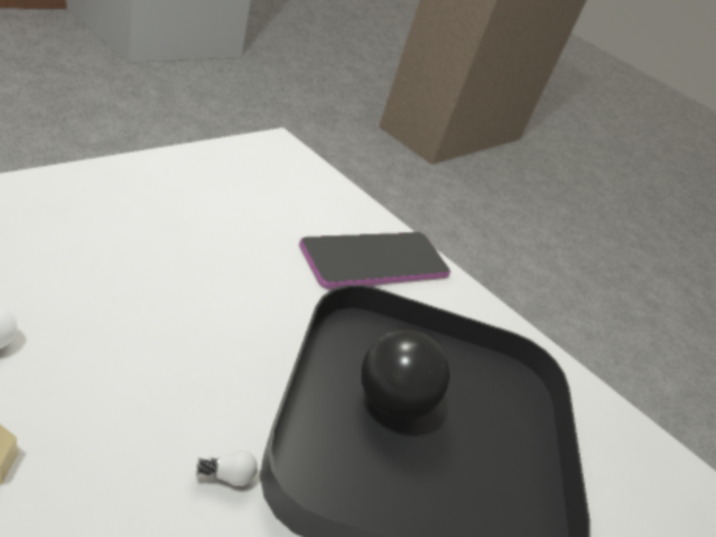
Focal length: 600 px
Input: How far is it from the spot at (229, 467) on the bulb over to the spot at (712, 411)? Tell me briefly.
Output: Roughly 61.8 in in a straight line.
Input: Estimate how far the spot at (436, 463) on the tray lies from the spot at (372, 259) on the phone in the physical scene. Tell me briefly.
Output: About 8.4 in apart.
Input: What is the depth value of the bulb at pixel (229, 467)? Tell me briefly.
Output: Maybe 14.2 in.
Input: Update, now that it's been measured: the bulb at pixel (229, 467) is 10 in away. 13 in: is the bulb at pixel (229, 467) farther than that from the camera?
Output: no
